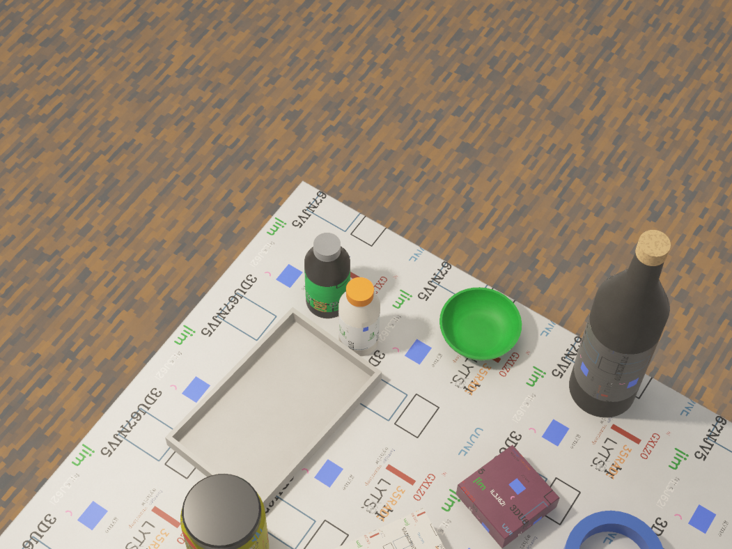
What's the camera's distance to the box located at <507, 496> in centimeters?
The camera is 145 cm from the box located at <507, 496>.
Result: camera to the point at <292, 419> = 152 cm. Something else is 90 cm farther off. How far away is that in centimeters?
That would be 242 cm.
